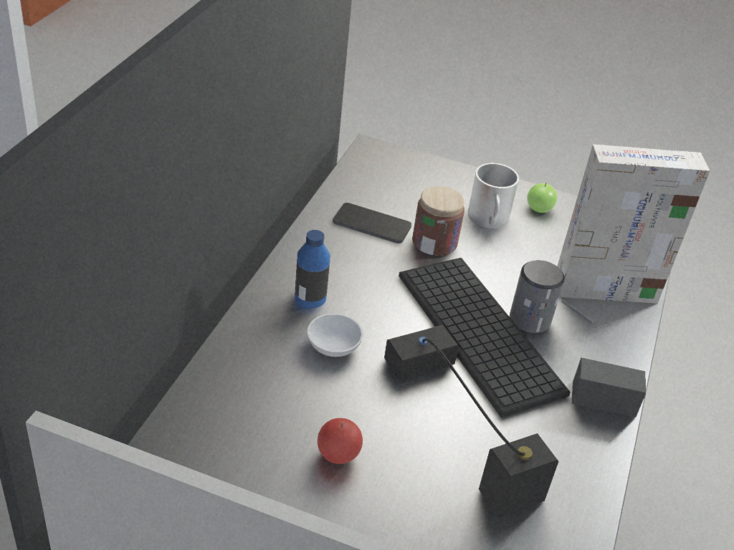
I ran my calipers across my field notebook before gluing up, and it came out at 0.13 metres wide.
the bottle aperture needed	0.05 metres
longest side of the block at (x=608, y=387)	0.11 metres
